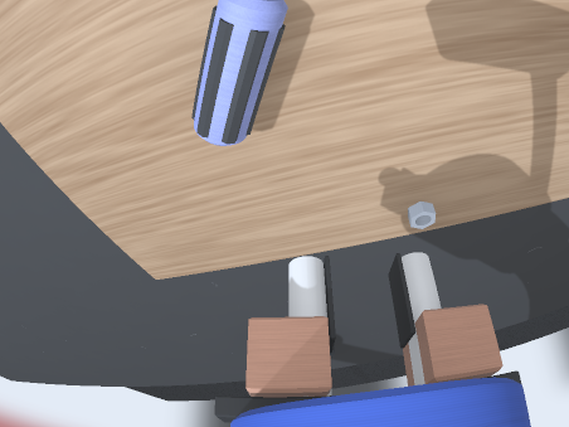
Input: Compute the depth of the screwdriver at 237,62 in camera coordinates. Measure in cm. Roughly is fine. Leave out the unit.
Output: 12
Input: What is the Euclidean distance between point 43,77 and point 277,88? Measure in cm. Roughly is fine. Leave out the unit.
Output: 11
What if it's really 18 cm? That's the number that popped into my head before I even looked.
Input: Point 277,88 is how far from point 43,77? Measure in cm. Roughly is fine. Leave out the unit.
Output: 11
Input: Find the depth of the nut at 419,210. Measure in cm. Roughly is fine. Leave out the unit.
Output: 21
